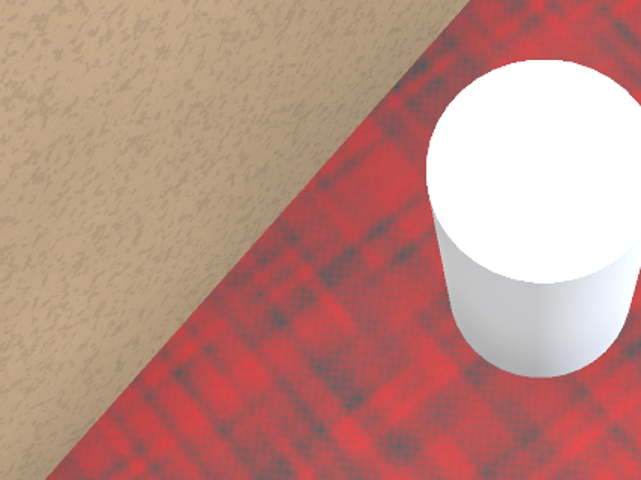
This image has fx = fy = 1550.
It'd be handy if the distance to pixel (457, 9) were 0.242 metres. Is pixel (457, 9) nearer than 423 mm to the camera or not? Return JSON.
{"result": true}
